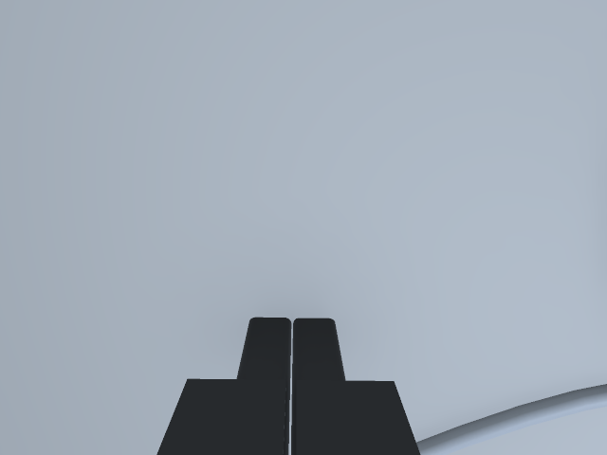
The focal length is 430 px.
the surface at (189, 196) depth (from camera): 12.7cm
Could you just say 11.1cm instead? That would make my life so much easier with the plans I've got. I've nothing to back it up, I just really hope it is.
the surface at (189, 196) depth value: 12.7cm
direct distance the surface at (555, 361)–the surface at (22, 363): 18cm
